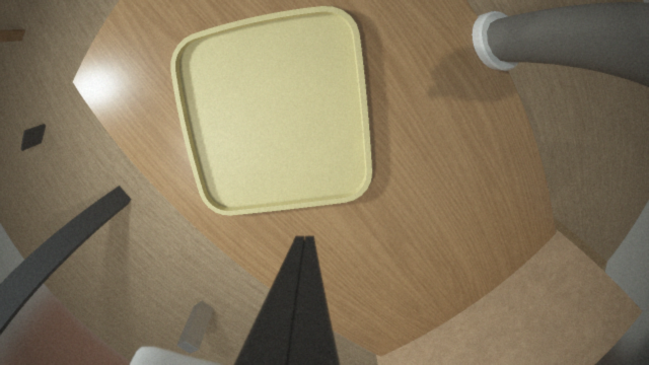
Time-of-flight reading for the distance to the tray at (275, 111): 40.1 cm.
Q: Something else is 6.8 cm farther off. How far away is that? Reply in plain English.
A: It works out to 46.9 cm.
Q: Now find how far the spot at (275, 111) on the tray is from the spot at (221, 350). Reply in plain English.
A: Straight line: 347.4 cm.
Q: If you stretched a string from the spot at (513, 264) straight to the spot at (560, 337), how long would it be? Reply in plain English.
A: Straight line: 27.5 cm.
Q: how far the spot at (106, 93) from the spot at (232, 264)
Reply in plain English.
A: It comes to 192.7 cm.
